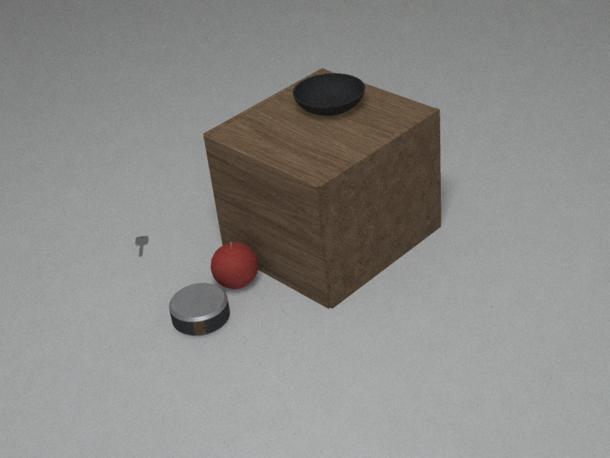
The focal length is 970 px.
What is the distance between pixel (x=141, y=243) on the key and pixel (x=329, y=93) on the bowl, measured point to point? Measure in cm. 39 centimetres
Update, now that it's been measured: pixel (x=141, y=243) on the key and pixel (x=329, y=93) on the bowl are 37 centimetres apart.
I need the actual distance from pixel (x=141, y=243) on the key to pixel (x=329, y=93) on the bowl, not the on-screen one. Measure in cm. 37 centimetres
